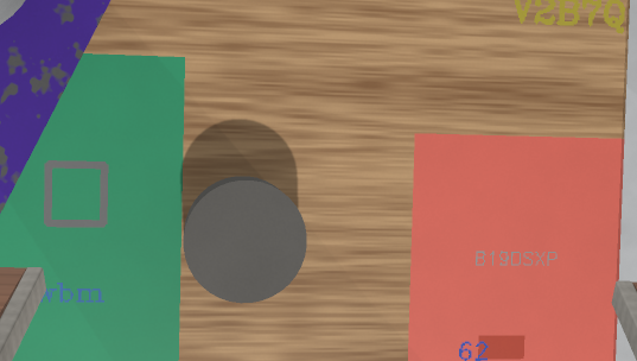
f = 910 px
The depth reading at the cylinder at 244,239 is 28.4 cm.
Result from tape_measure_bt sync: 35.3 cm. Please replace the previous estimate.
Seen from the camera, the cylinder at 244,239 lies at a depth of 35.3 cm.
